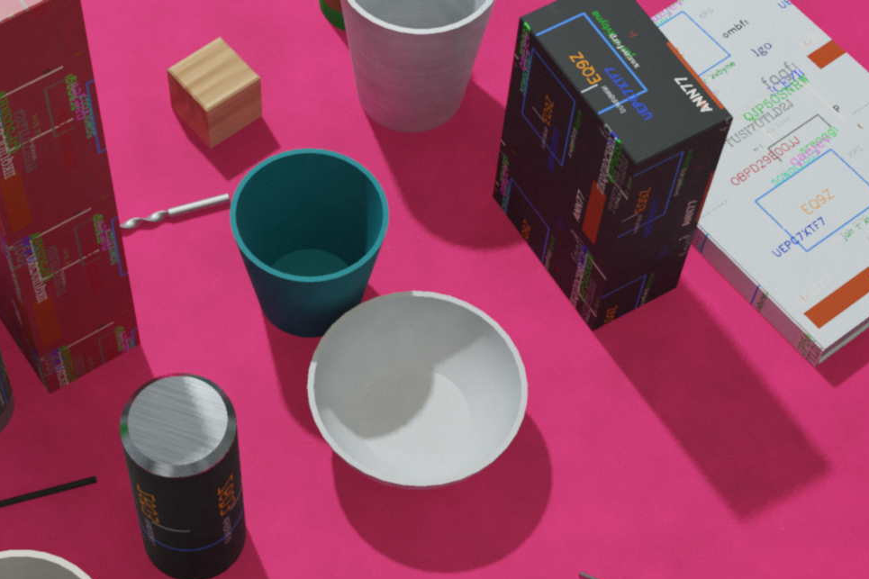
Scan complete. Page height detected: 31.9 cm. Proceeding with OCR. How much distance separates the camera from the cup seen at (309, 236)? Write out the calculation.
Actual span ≈ 8.1 cm
Opposite edges: (244, 265), (388, 211)
Apparent span = sqrt((388 - 244)^2 + (265 - 211)^2) = 154 px
Focal length ≈ 1810 px
Distance = focal length * actual span / apparent span = 1810 * 8.1 / 154 = 95.2 cm
